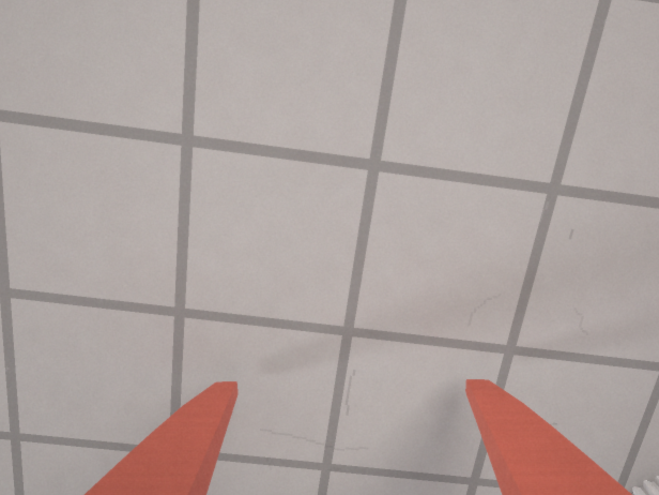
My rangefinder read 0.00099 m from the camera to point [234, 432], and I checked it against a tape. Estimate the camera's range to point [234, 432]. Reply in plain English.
I think there's been a mix-up: it looks like 0.149 m, not 0.00099 m.
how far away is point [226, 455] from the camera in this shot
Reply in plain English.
Close to 0.152 m.
